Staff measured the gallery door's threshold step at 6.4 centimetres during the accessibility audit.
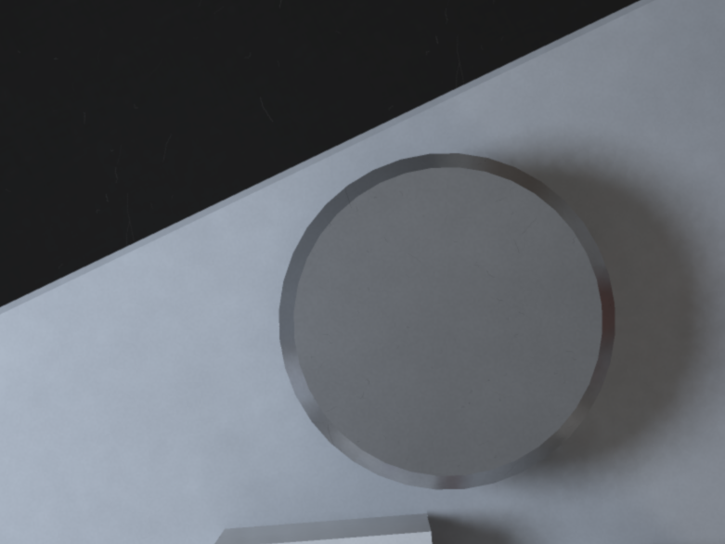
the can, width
The width of the can is 8.4 centimetres.
